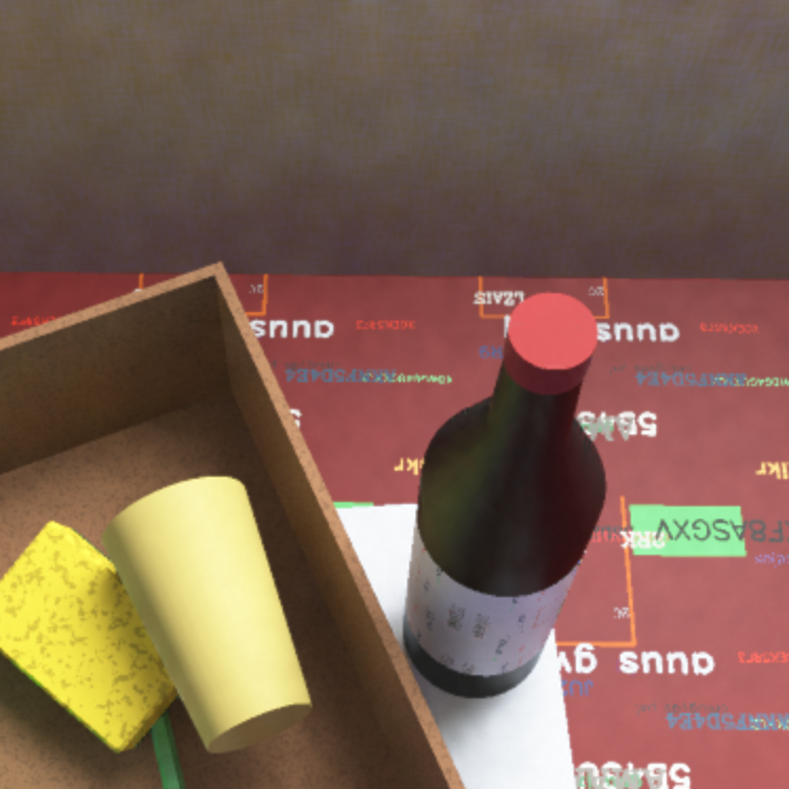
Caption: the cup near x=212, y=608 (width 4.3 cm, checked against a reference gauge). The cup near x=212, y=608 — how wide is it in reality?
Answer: 4.3 cm.
